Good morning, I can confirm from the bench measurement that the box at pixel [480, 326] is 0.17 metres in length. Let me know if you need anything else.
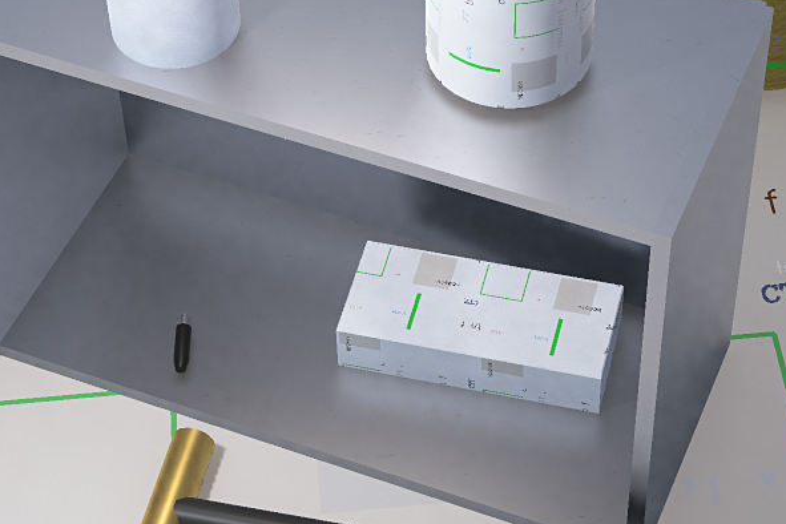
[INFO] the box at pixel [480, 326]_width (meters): 0.08
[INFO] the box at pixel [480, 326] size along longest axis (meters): 0.17
